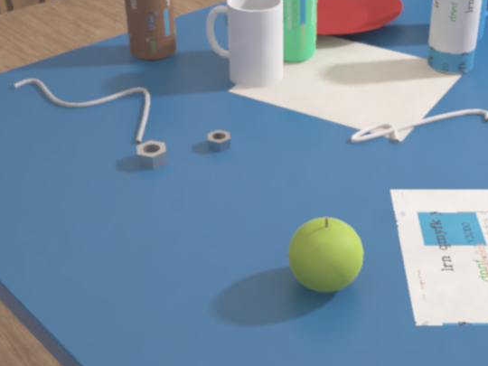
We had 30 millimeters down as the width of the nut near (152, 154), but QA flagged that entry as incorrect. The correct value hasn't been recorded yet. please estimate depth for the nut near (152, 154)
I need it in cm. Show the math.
True span: about 3.1 cm
Opposite edges: (137, 155), (165, 153)
Span in pixels = sqrt((165 - 137)^2 + (155 - 153)^2) = 28 px
Focal length: about 790 px
Depth = focal length * true span / span in pixels = 790 * 3.1 / 28 = 87.5 cm
